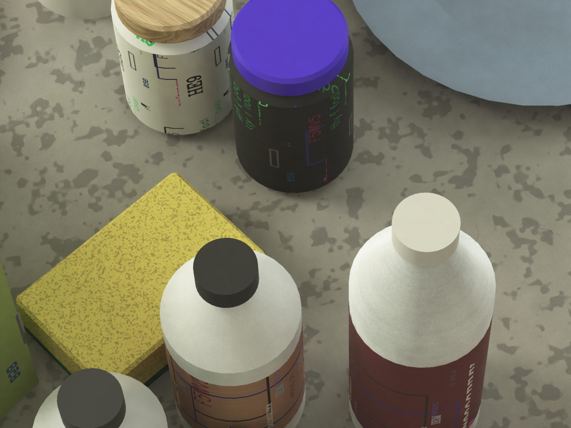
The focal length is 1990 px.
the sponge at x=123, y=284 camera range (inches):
40.8
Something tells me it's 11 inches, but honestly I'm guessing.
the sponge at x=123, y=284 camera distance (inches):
40.8
